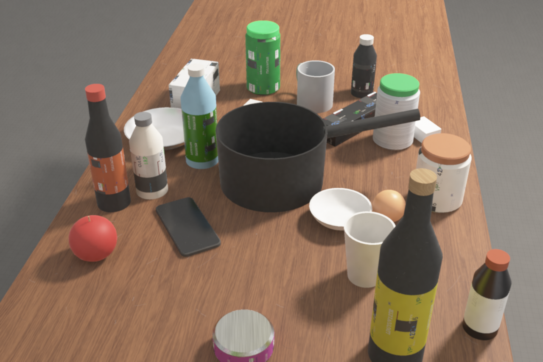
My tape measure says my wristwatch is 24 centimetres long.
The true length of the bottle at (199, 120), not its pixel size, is 21 centimetres.
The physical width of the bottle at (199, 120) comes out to 6 centimetres.
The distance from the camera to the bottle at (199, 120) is 124 centimetres.
